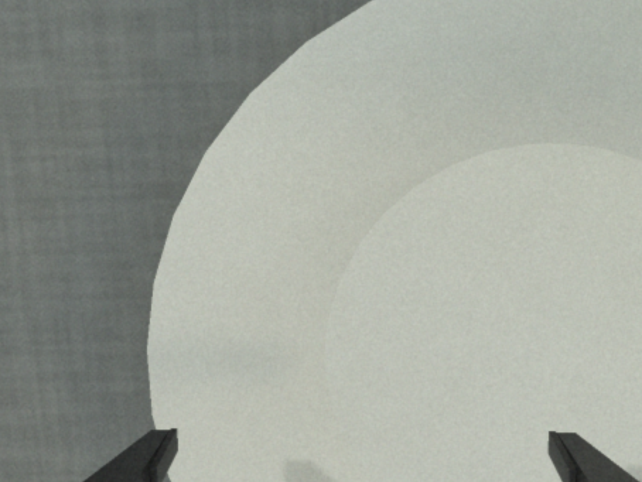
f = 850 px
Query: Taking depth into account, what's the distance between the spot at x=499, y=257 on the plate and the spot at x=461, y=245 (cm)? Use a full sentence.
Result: The straight-line distance between the spot at x=499, y=257 on the plate and the spot at x=461, y=245 is 0.9 centimetres.
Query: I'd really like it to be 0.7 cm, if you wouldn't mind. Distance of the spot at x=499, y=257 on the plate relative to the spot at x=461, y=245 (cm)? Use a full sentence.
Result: The direct distance between the spot at x=499, y=257 on the plate and the spot at x=461, y=245 works out to 0.9 centimetres.
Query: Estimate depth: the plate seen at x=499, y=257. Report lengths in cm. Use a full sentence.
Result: The camera sees the plate seen at x=499, y=257 at a depth of 18 centimetres.
